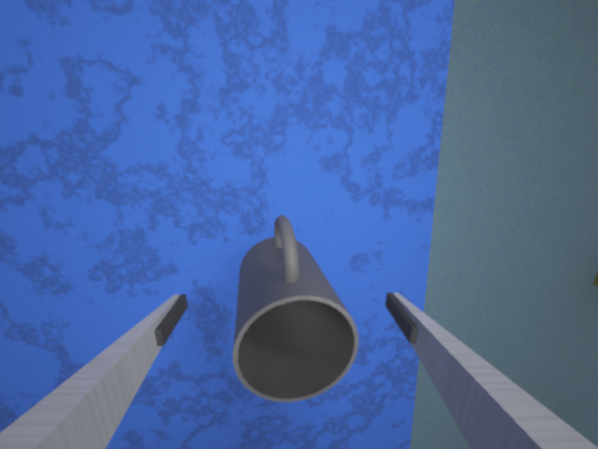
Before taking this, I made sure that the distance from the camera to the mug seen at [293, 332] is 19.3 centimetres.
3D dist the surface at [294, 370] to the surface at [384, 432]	25.3 centimetres
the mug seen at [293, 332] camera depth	19.3 centimetres
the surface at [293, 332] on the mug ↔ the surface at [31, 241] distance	21.4 centimetres
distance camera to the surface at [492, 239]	102 centimetres
